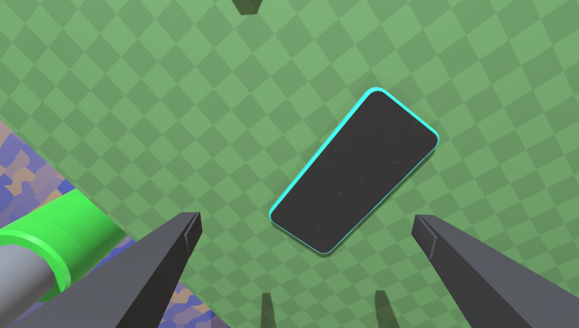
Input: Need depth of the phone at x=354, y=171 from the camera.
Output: 20.9 centimetres
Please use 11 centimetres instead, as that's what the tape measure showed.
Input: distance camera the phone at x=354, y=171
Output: 11 centimetres
